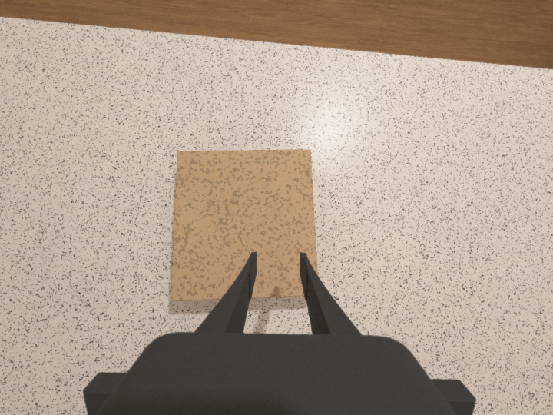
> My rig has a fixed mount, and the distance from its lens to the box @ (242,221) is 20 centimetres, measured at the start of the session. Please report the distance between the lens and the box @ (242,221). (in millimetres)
Along the camera's viewing axis, the box @ (242,221) is 200 mm out.
